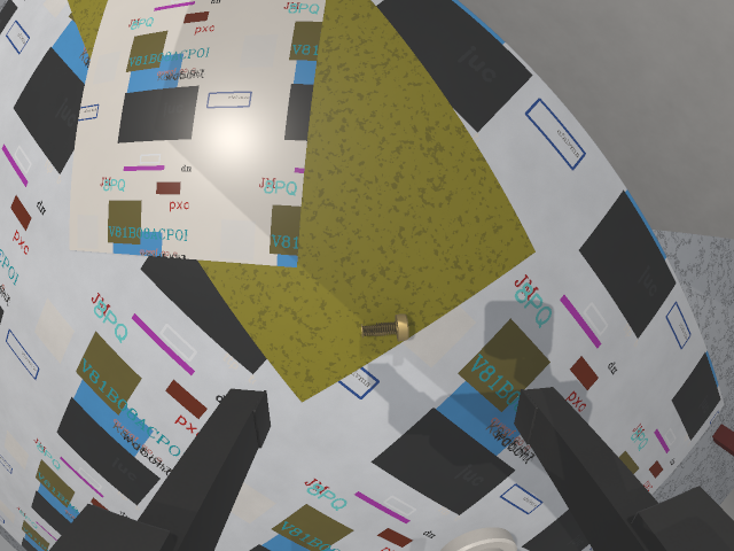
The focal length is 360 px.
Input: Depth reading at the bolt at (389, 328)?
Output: In camera coordinates, the bolt at (389, 328) has a depth of 245 mm.
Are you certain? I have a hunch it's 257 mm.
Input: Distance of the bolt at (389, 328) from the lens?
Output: The depth of the bolt at (389, 328) is 245 mm.
